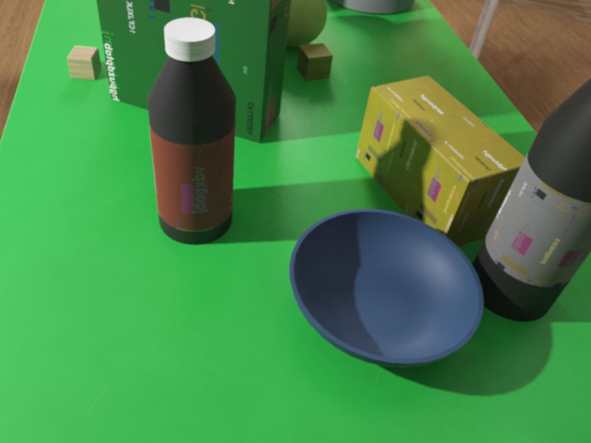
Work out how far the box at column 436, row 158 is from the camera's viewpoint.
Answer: 40.5 centimetres
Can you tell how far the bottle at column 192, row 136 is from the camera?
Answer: 35.2 centimetres
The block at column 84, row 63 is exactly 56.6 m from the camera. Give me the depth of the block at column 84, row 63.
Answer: That 56.6 m doesn't fit this picture. I'd estimate 56.6 centimetres.
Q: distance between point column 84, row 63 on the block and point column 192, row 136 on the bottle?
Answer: 27.2 centimetres
